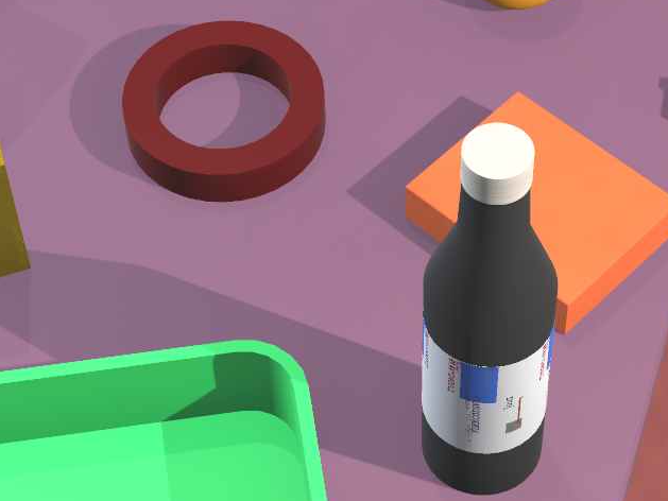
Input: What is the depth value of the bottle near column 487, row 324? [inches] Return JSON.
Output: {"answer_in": 35.4}
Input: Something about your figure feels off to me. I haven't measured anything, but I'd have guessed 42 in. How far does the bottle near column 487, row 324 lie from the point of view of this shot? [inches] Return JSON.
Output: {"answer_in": 35.4}
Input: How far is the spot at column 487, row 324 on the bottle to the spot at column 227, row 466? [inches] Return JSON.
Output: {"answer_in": 7.4}
